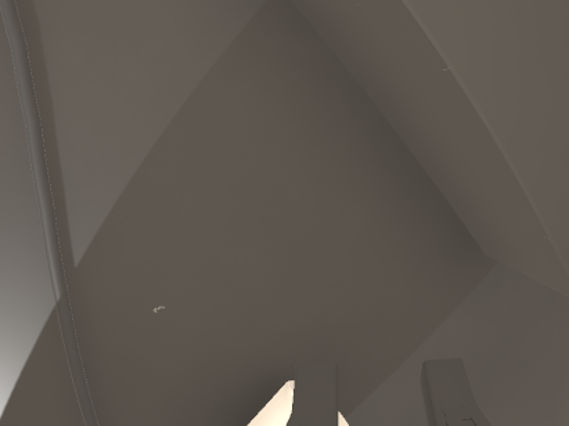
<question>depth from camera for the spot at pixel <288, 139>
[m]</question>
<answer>About 0.15 m.</answer>
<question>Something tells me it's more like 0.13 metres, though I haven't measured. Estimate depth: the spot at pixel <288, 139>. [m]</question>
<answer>About 0.15 m.</answer>
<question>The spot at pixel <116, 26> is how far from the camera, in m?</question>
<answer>About 0.126 m.</answer>
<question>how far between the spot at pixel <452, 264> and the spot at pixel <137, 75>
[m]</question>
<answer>About 0.144 m.</answer>
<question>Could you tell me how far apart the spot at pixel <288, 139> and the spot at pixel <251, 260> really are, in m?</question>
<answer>About 0.044 m.</answer>
